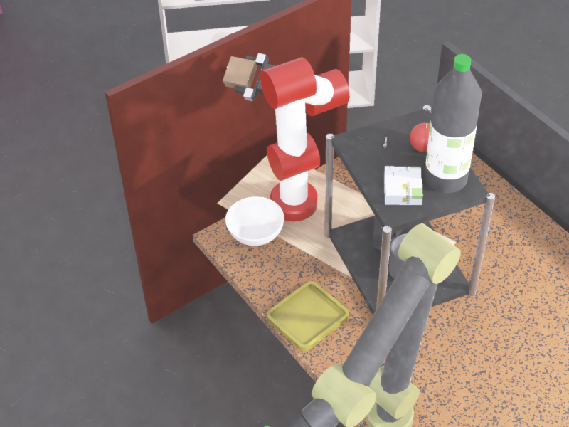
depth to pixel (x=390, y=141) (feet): 7
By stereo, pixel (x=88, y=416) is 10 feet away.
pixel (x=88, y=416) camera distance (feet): 10
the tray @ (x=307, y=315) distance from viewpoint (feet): 8
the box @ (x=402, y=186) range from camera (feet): 7
